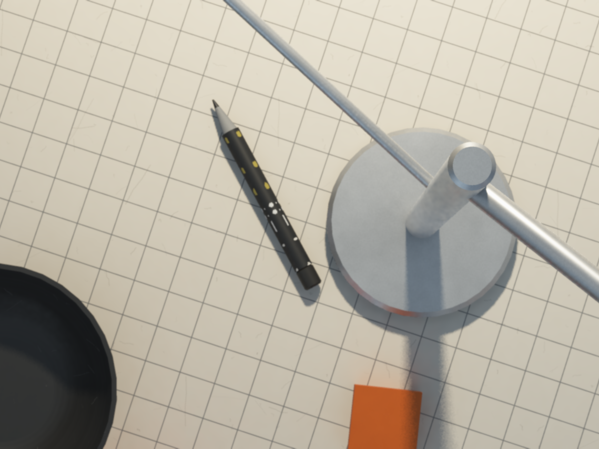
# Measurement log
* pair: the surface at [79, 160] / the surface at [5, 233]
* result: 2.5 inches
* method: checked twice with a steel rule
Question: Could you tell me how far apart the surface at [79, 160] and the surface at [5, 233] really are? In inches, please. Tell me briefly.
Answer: I get 2.5 inches.

